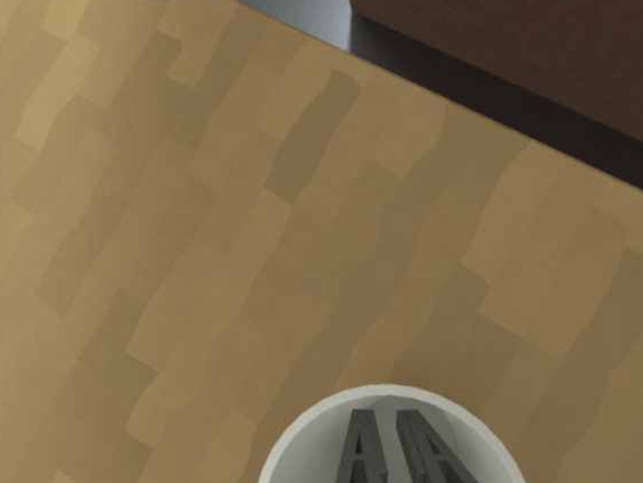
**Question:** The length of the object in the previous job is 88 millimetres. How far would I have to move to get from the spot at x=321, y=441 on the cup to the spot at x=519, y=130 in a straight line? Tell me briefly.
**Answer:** Roughly 922 millimetres.

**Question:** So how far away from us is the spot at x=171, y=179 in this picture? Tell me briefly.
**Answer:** Roughly 314 millimetres.

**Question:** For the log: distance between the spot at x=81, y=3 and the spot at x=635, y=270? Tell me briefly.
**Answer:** That's roughly 330 millimetres.

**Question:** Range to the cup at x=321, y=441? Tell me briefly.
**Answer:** Around 219 millimetres.

